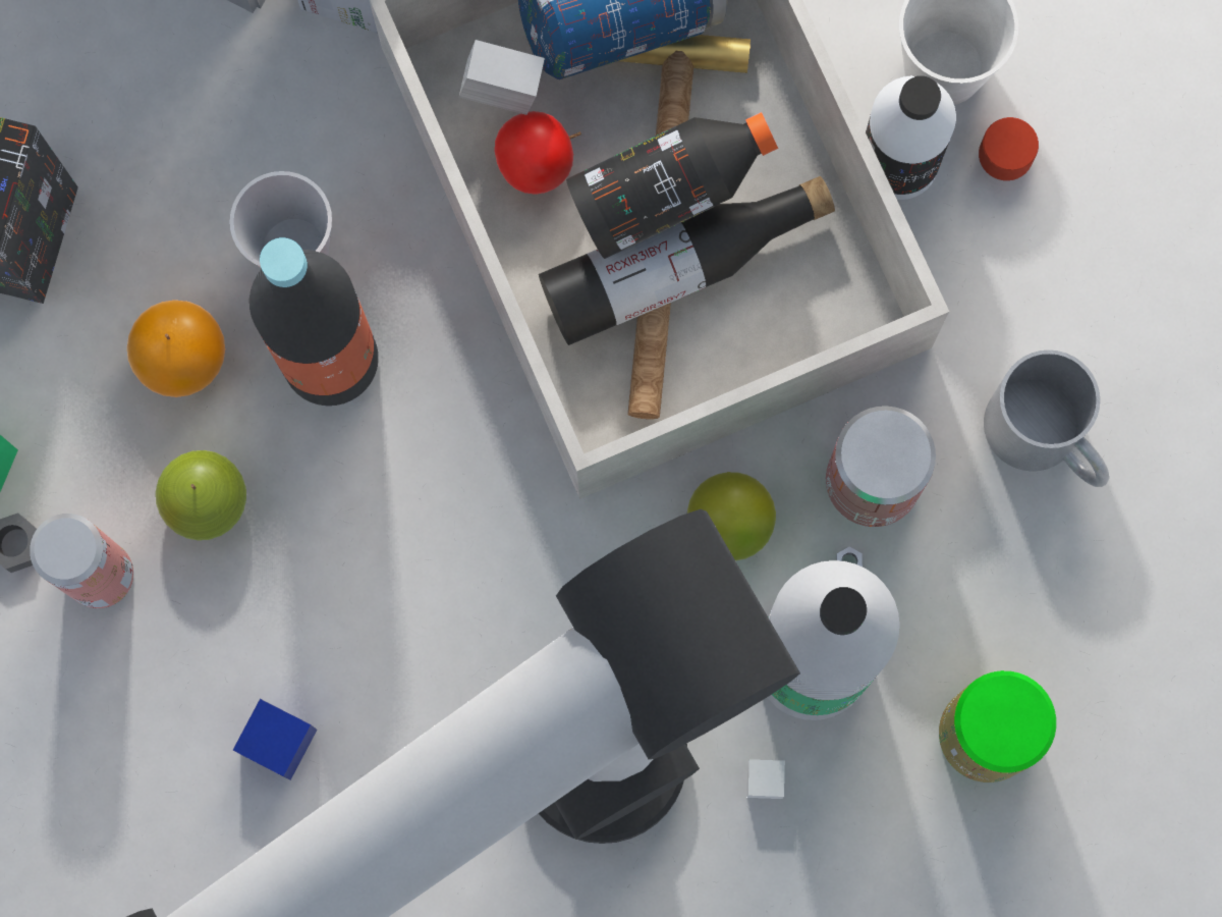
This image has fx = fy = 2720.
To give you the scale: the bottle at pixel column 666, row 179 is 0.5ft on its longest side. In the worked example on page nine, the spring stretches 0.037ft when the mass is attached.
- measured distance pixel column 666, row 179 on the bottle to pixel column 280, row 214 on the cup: 1ft
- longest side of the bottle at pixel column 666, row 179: 0.5ft
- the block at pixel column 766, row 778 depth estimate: 6.6ft
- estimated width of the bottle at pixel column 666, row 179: 0.2ft
